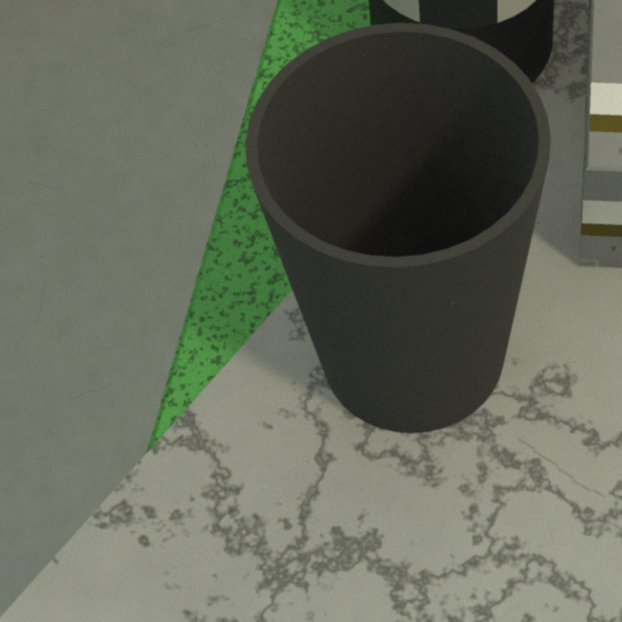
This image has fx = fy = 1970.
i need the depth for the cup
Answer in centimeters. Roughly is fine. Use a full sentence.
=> The depth of the cup is 56 cm.
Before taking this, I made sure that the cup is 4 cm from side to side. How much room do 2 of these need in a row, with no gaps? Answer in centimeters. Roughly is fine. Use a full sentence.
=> It works out to 8 cm.
